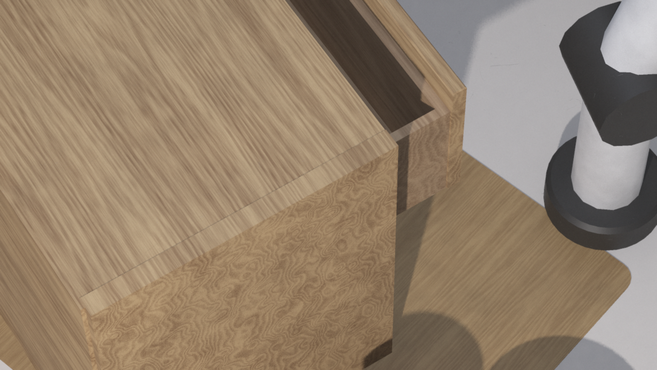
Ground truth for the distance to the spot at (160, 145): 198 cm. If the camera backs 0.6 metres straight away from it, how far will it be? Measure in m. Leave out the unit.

2.58

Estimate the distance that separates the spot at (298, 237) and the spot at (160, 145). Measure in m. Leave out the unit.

0.14

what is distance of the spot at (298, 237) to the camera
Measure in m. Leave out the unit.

2

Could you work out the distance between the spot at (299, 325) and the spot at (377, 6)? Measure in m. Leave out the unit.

0.29

